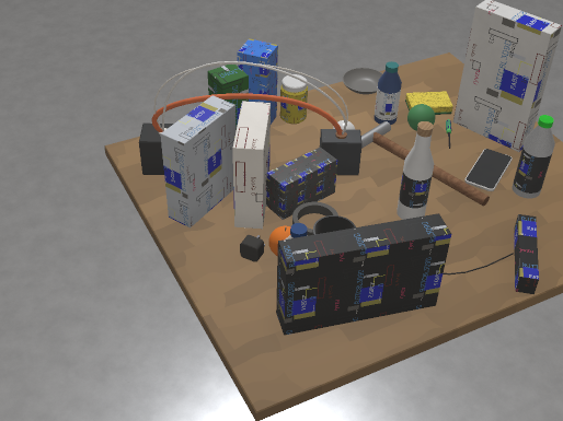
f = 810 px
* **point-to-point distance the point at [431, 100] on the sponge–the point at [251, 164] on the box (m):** 0.65
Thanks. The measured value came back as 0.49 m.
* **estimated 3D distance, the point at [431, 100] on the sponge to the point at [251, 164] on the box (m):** 0.49
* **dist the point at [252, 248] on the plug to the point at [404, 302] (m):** 0.24
